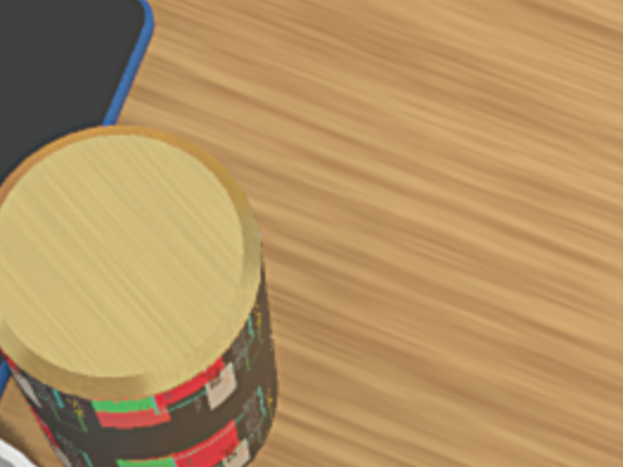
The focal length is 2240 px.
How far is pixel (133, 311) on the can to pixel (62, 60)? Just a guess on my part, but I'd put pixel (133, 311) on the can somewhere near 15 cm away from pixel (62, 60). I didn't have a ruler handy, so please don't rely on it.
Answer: 16.3 cm
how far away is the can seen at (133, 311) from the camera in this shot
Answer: 50.3 cm
